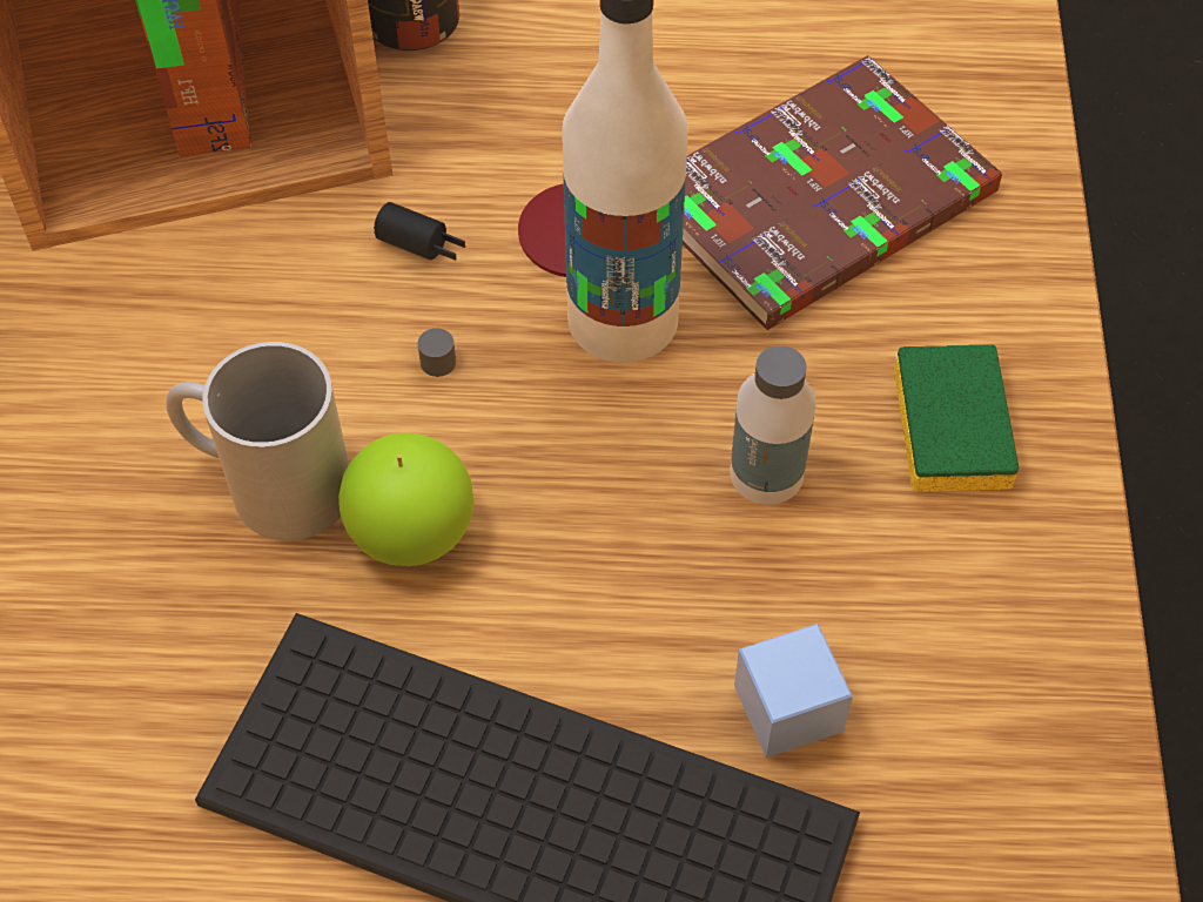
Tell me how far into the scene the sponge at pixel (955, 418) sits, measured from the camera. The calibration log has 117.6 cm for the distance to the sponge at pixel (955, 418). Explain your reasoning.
Depth ≈ 117.6 cm (from the question)
Answer: 117.6 cm
